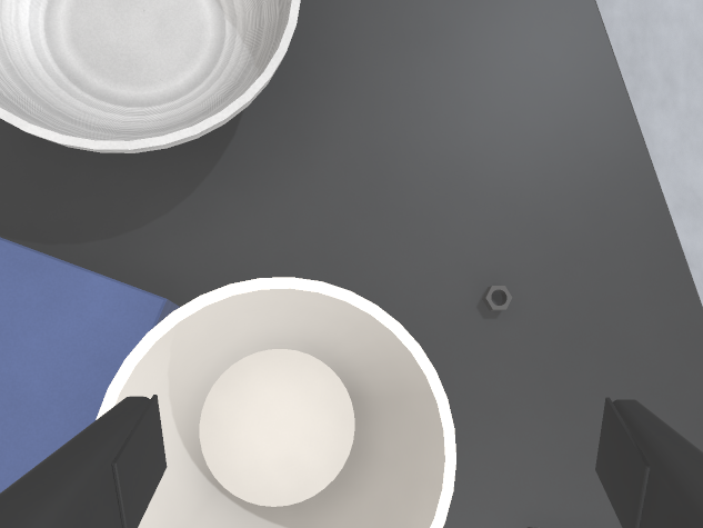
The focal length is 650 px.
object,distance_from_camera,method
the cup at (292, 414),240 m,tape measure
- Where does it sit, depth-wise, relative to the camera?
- It looks closer to 243 millimetres, so I'd double-check that 240 m.
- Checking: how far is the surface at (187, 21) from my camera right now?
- roughly 262 millimetres
